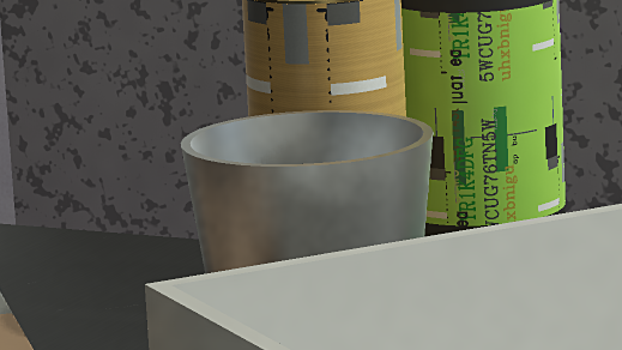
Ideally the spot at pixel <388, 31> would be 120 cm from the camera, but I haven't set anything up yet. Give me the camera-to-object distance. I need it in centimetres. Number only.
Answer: 112.1
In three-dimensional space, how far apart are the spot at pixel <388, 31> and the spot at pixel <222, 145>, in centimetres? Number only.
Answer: 7.4
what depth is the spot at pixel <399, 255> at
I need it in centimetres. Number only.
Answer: 100.7
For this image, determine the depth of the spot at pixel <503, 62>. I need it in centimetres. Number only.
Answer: 116
